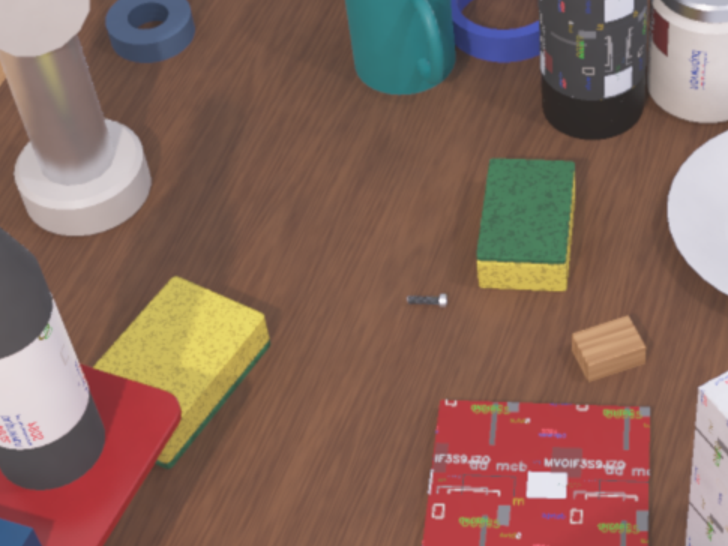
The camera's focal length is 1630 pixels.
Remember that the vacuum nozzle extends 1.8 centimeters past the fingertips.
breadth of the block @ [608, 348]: 4.3 centimeters
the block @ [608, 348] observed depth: 104 centimeters
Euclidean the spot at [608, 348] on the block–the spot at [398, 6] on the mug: 30.2 centimeters
